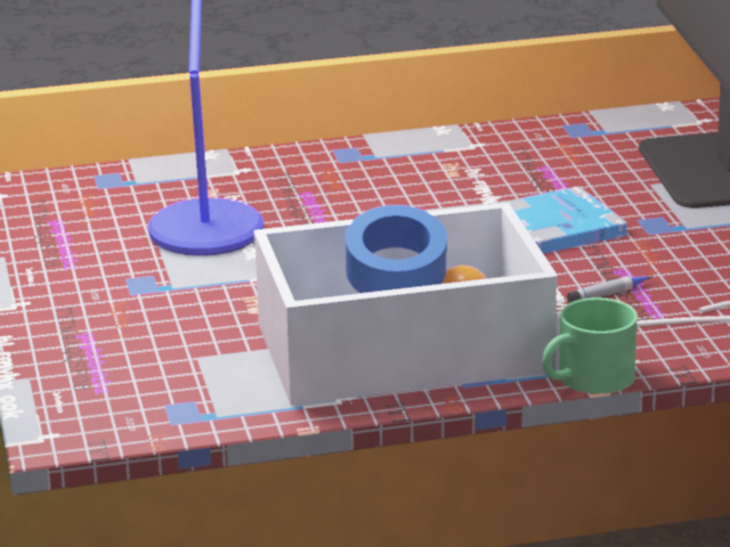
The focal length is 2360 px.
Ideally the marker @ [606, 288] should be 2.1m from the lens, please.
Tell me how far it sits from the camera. roughly 2.78m
